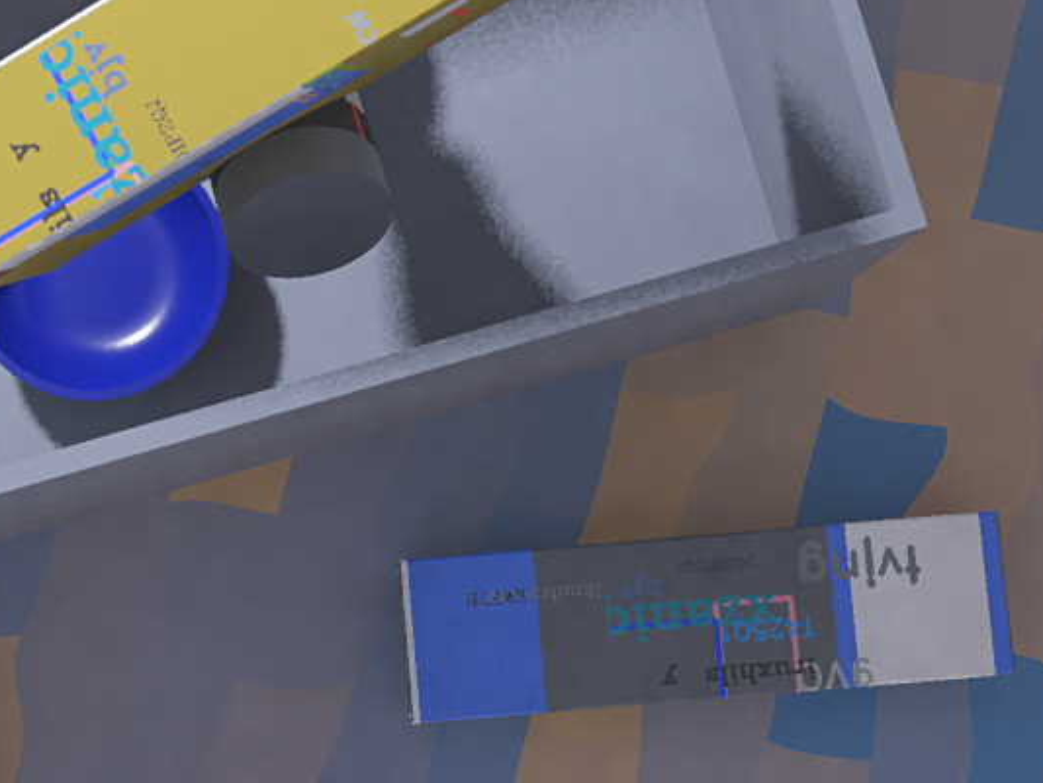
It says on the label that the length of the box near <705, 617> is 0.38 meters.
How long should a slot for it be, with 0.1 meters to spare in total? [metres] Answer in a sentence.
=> It works out to 0.48 meters.
